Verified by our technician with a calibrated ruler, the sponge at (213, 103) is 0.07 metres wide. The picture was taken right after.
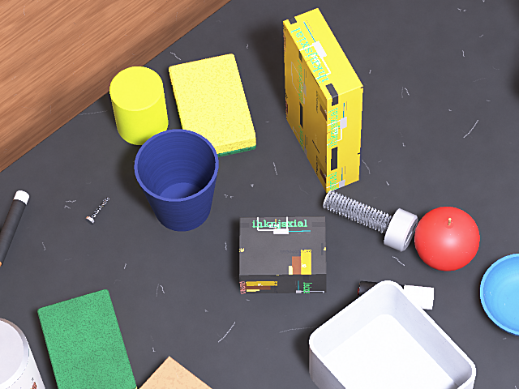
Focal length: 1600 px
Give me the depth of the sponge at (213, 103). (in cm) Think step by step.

Physical size ≈ 7.0 cm, as given
Opposite edges: (179, 115), (245, 99)
Size in pixels = √((245 - 179)² + (115 - 99)²) = 68 px
Distance from the camera = focal length · physical size / size in pixels = 1600 · 7.0 / 68 = 164.7 cm
